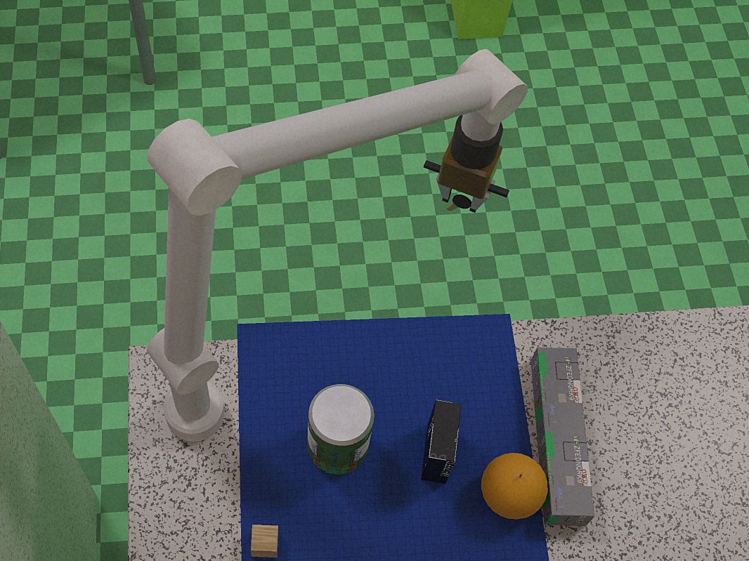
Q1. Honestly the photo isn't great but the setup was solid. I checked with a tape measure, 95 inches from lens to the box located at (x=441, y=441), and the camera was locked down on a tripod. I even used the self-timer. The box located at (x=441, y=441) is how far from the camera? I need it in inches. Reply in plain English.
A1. The answer is 95 inches.

